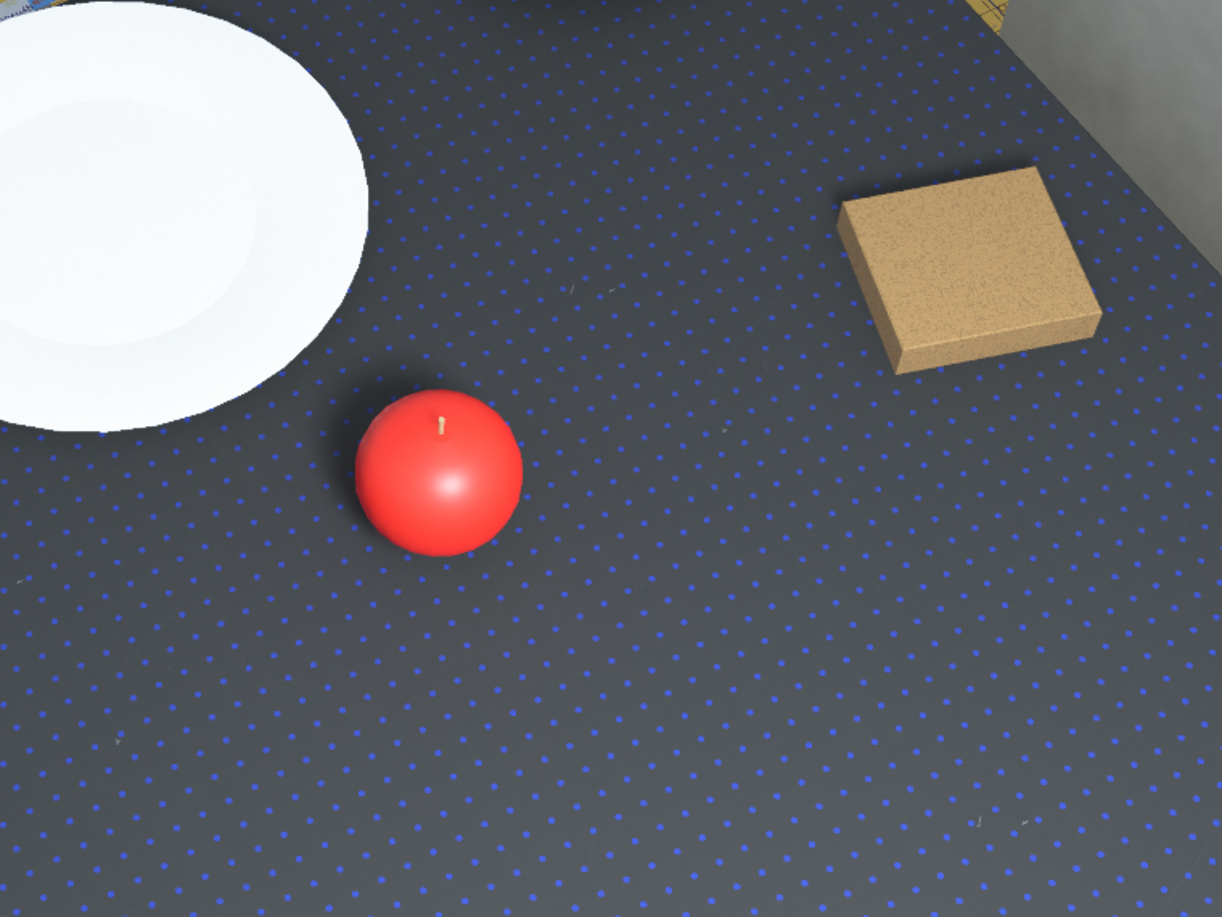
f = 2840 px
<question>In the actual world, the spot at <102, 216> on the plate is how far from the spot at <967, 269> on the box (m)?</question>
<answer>0.41 m</answer>
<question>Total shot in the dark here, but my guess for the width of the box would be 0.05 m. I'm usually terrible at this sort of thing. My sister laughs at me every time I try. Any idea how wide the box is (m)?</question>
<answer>0.1 m</answer>
